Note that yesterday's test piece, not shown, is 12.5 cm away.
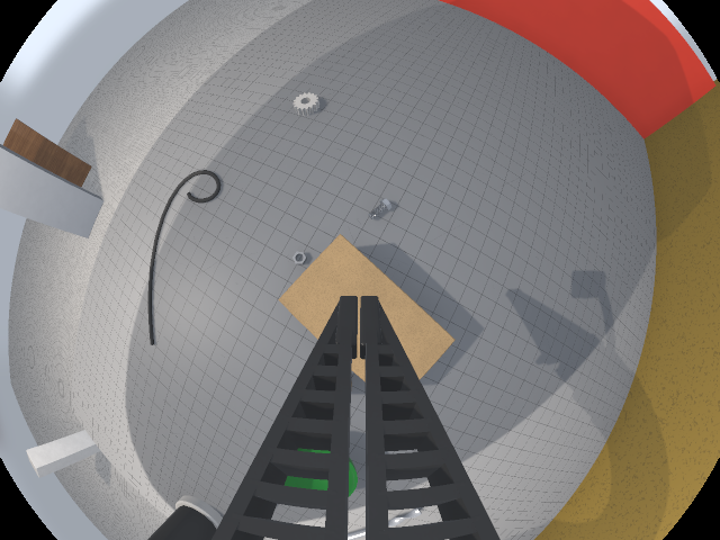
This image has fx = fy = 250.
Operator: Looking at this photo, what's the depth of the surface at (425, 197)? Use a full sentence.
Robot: Along the camera's viewing axis, the surface at (425, 197) is 27.5 cm out.
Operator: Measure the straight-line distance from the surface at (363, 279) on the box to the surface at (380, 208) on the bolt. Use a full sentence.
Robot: The segment joining the surface at (363, 279) on the box and the surface at (380, 208) on the bolt has a length of 9.5 cm.
